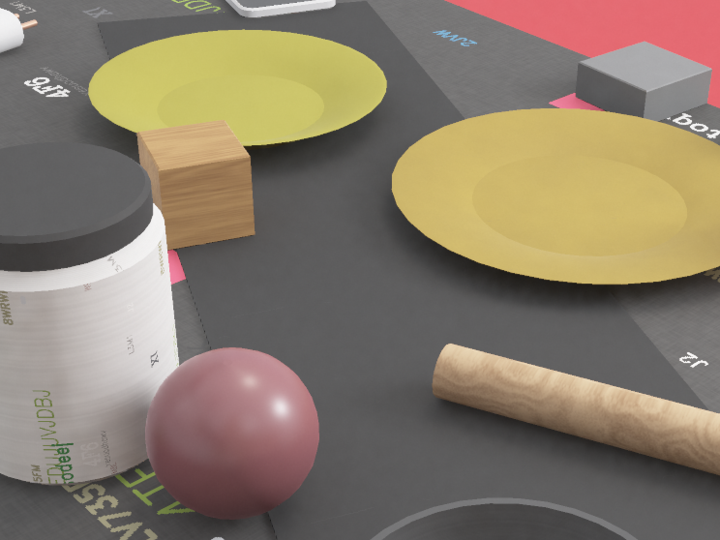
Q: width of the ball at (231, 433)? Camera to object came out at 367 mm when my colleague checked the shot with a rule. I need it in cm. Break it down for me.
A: Distance = 36.7 cm (given)
Edge pixels: (171, 494), (293, 372)
Size in pixels = sqrt((293 - 171)^2 + (494 - 372)^2) = 173 px
Focal length: about 1310 px
True size = distance * size in pixels / focal length = 36.7 * 173 / 1310 = 4.8 cm
